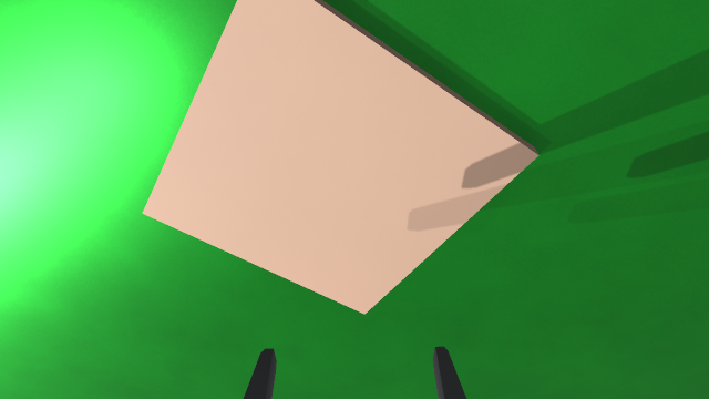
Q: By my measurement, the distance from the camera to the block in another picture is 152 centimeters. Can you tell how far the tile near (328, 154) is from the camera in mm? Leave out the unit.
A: 144
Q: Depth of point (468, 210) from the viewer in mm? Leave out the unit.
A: 155
